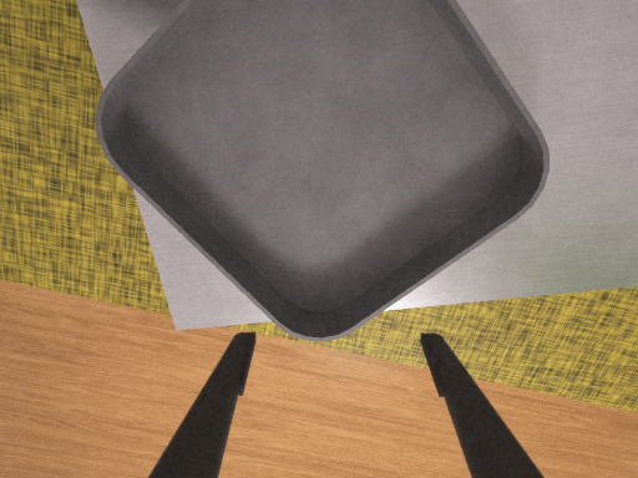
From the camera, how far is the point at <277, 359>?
~1255 mm
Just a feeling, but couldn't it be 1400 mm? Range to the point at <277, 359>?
~1255 mm
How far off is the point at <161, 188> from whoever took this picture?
~410 mm
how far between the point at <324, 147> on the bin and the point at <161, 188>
~158 mm
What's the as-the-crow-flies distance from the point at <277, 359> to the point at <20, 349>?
~744 mm
